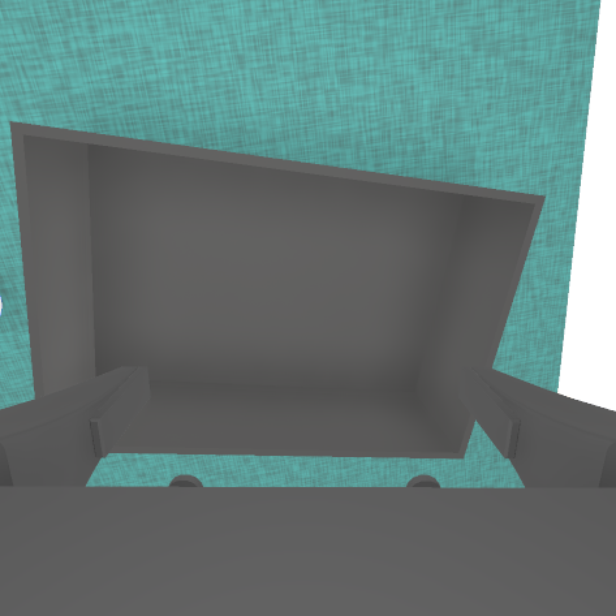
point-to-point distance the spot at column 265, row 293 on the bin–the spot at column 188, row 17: 14.8 centimetres
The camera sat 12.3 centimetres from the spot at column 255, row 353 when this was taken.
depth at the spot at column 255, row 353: 12.3 centimetres
